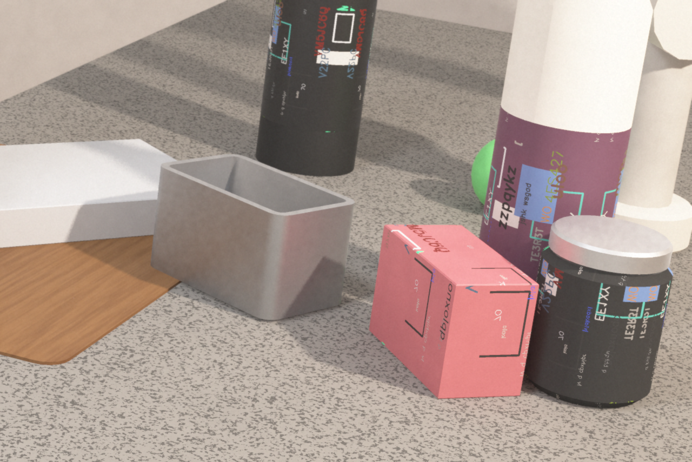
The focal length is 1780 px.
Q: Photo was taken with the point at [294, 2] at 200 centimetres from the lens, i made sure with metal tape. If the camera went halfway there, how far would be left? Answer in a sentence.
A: Going by the figure you gave, it's 100 centimetres.
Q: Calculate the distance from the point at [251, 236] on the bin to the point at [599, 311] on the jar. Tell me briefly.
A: 31.8 centimetres
